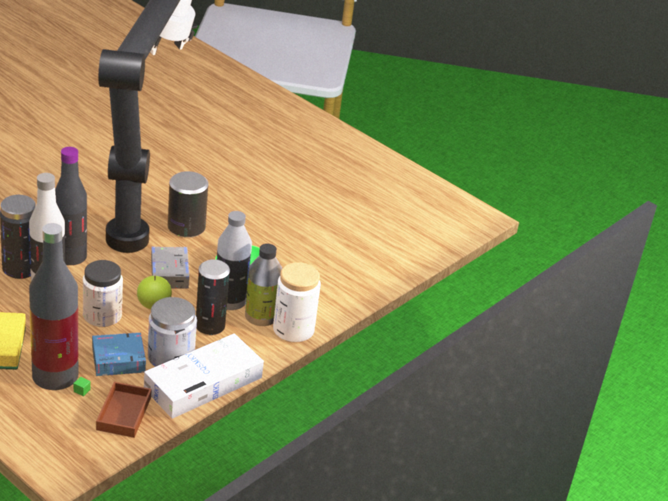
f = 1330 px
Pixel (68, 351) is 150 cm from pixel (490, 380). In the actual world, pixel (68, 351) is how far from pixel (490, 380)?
It comes to 150 cm.
